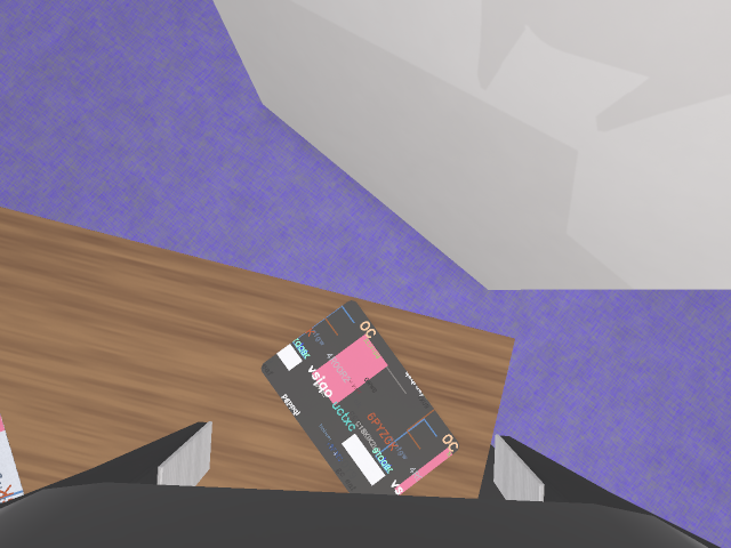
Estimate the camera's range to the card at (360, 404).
17.7 cm.
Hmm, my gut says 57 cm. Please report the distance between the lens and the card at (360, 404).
17.7 cm.
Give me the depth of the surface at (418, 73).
39.4 cm.
